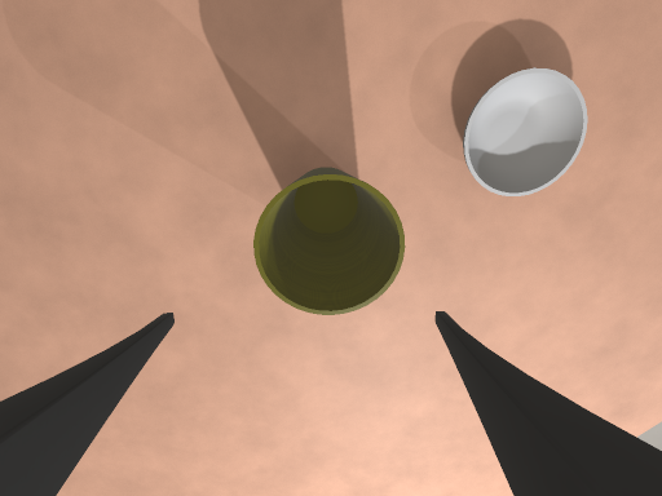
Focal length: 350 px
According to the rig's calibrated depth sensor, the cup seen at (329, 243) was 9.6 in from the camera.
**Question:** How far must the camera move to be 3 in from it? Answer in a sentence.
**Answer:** That would be 6.6 in.

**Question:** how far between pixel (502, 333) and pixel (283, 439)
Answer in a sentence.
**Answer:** The distance from pixel (502, 333) to pixel (283, 439) is 9 in.

